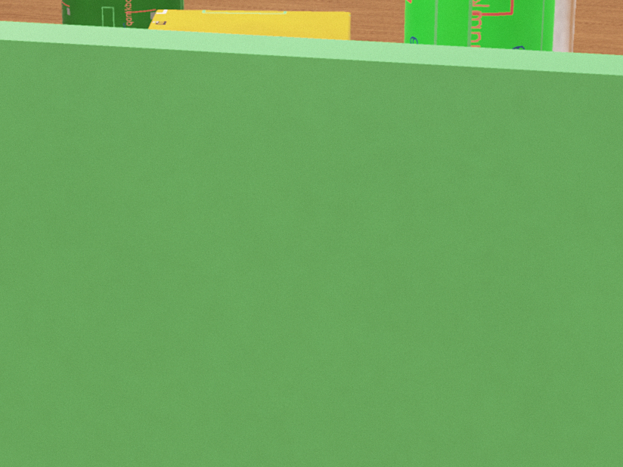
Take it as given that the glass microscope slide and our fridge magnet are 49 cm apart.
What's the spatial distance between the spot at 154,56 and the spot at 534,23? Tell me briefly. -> Around 59.2 cm.
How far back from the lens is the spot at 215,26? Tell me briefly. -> Roughly 88 cm from the viewpoint.
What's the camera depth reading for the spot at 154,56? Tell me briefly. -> 49.3 cm or so.
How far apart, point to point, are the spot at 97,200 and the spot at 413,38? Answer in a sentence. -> I'd say 58.4 cm.
